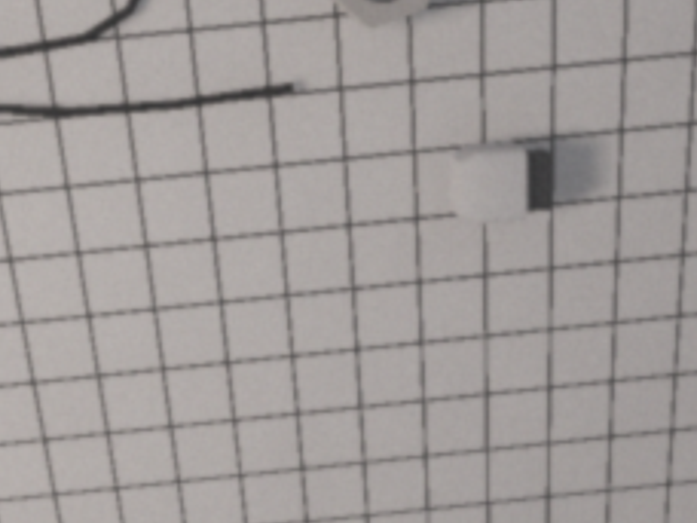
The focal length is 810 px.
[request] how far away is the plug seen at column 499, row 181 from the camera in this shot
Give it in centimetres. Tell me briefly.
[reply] I'd estimate 28 centimetres.
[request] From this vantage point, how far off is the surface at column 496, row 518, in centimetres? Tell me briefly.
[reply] Its depth is about 35 centimetres.
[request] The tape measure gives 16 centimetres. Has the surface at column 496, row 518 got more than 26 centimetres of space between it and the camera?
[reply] No.
